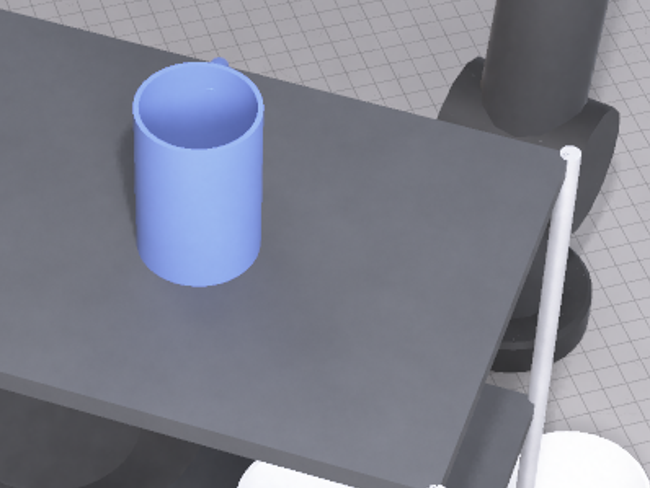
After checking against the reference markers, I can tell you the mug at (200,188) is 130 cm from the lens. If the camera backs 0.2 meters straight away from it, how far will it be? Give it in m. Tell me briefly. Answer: That comes to 1.5 meters.
